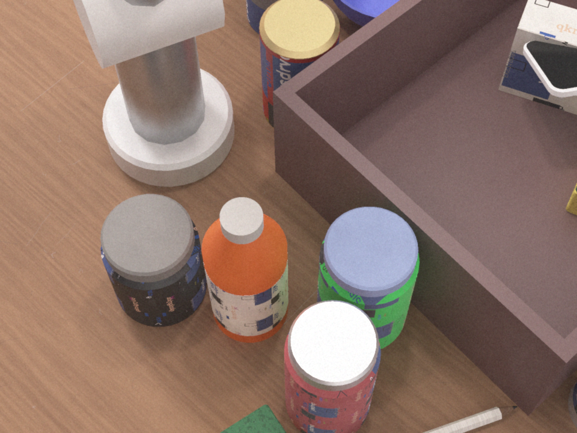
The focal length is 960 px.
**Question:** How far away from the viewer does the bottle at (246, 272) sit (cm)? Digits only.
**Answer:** 68

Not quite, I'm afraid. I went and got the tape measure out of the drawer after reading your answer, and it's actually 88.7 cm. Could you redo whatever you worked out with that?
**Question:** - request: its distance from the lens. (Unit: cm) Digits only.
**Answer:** 88.7

